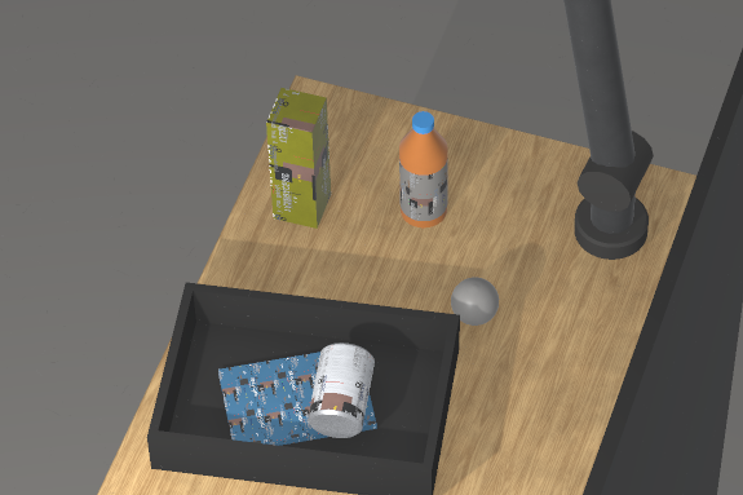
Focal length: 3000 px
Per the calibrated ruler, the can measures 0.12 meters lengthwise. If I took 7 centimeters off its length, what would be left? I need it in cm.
5 centimeters

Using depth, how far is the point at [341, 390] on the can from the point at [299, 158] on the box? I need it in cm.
35 centimeters

